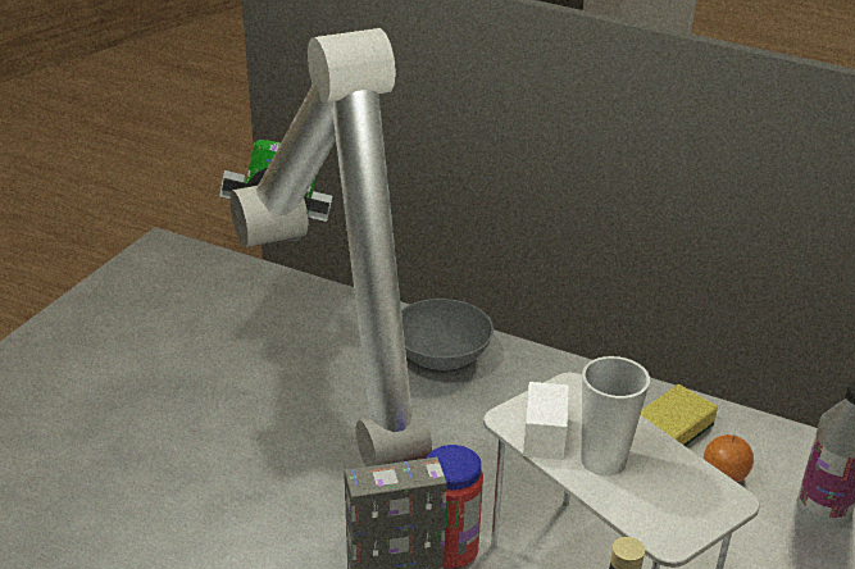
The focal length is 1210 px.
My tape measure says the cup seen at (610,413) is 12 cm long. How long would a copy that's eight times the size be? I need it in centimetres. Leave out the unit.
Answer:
96
